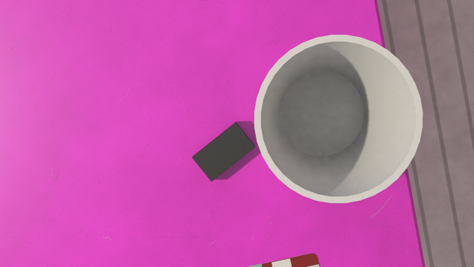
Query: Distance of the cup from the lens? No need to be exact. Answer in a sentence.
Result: Seen from the camera, the cup lies at a depth of 0.46 m.
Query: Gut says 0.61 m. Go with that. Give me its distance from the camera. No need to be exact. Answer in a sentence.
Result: Along the camera's viewing axis, the cup is 0.46 m out.
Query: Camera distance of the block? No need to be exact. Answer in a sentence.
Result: The camera depth at the block is 0.45 m.
